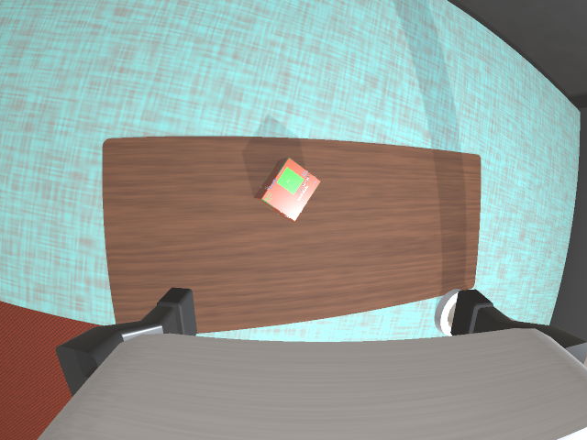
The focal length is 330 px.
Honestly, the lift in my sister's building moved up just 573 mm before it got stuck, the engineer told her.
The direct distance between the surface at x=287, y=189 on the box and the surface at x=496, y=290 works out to 525 mm.
